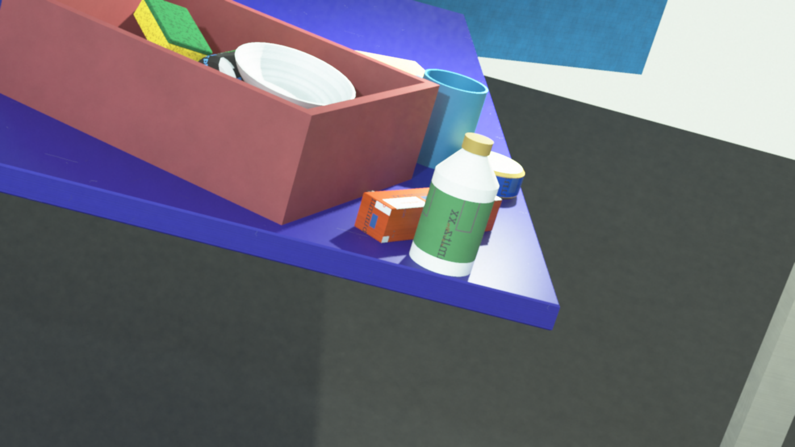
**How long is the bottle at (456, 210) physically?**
0.15 m

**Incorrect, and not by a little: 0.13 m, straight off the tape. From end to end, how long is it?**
0.13 m

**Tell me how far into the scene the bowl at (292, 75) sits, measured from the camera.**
1.47 m

